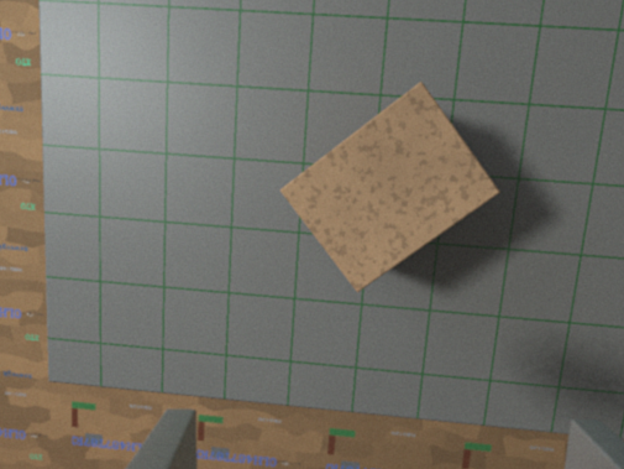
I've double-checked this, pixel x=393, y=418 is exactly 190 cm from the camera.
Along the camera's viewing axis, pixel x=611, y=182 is 43.6 cm out.
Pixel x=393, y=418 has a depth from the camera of 190 cm.
